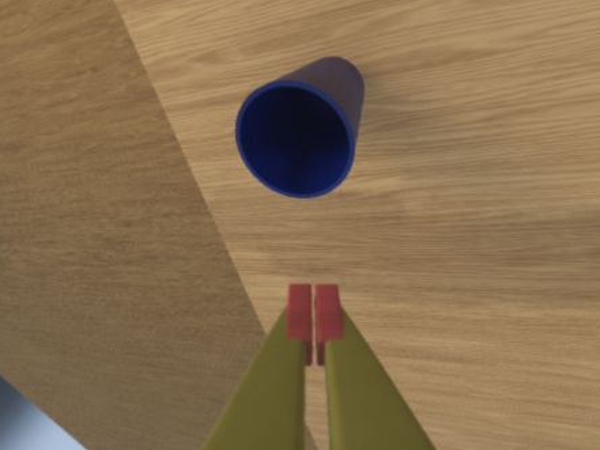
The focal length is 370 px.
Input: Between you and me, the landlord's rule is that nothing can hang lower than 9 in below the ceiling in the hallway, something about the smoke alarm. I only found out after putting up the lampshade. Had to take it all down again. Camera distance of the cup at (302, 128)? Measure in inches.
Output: 11
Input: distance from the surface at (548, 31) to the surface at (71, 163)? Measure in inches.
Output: 75
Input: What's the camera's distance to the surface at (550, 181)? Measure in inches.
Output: 11
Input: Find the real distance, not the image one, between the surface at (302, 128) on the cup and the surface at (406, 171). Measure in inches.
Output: 4
